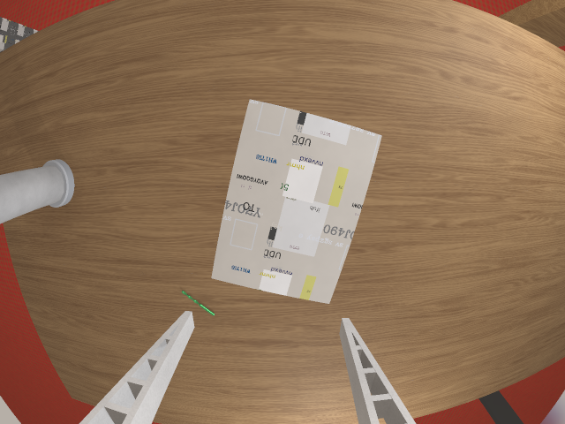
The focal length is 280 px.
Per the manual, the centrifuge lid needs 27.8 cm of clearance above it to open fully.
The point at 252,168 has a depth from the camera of 41.4 cm.
